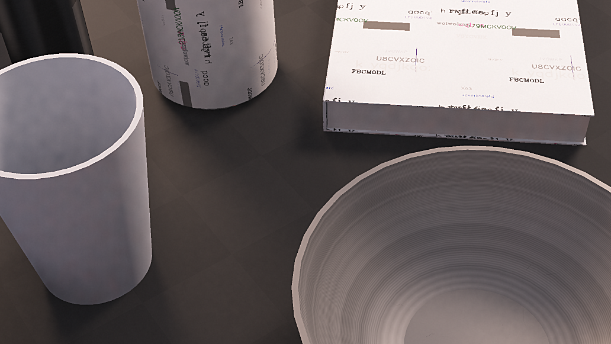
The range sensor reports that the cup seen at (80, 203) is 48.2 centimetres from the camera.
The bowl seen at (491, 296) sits 54.9 centimetres from the camera.
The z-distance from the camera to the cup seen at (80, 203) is 48.2 centimetres.
